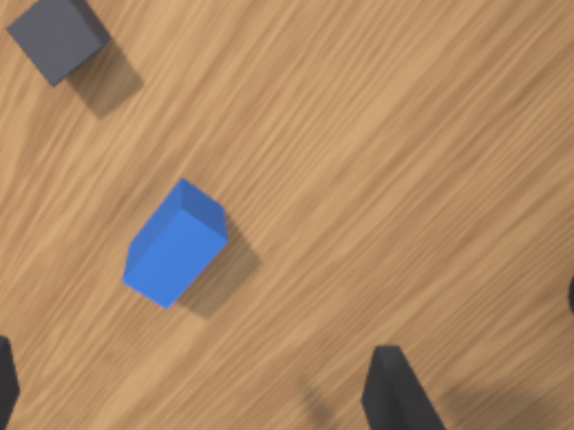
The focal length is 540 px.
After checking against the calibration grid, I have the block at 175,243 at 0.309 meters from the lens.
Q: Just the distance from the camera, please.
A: 0.309 meters
